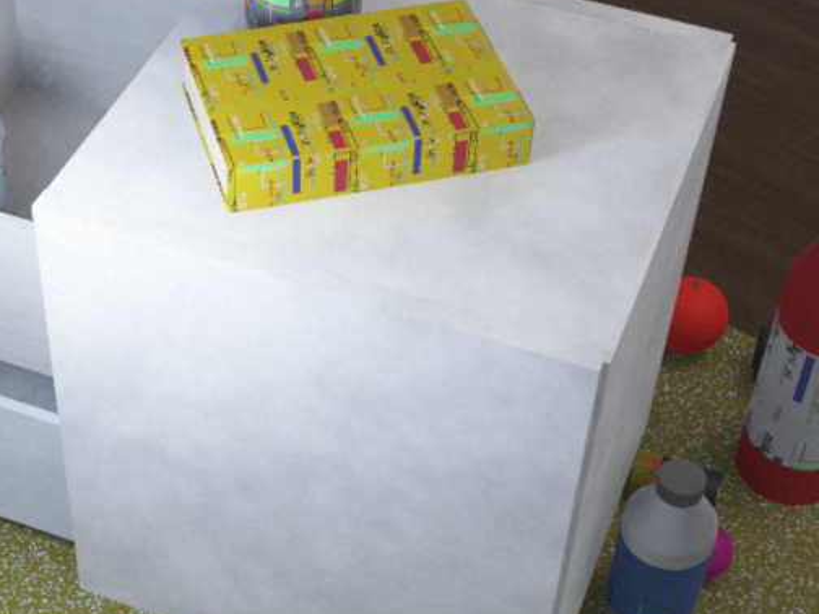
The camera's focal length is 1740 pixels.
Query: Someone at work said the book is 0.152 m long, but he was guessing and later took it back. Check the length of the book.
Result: 0.179 m.
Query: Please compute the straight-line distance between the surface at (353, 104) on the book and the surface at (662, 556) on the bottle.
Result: 0.362 m.
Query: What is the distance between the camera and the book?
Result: 0.965 m.
